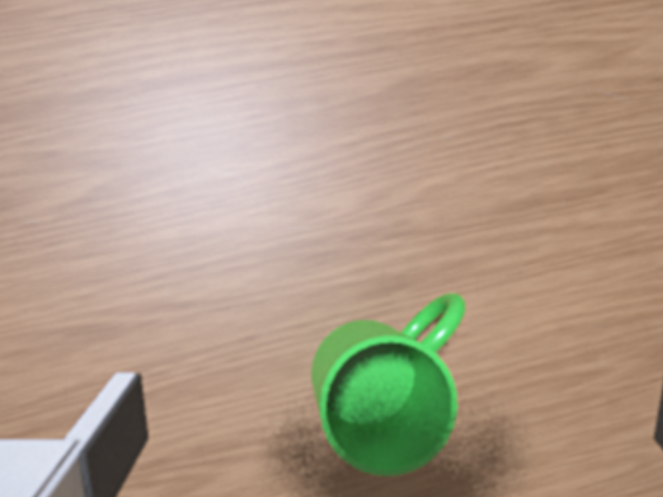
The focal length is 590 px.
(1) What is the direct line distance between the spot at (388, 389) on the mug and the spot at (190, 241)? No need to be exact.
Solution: 16 cm
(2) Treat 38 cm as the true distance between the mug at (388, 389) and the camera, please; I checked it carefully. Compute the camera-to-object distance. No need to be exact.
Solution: 38 cm
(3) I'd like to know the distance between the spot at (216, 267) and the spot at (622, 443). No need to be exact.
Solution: 30 cm
